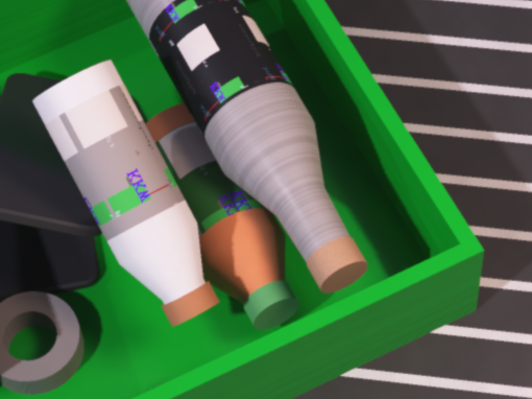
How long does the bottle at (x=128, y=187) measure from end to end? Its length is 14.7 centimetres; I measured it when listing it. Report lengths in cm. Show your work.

Real span = 14.7 cm (from the question)
No estimate is needed, so the answer is 14.7 cm.
